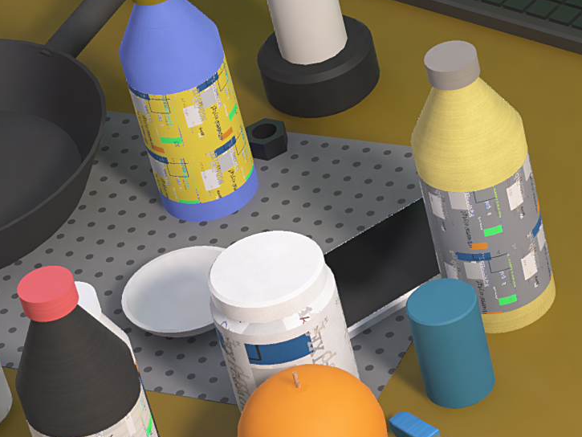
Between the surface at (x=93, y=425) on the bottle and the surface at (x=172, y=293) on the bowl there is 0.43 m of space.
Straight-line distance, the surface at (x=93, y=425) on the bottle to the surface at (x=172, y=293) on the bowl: 0.43 m.
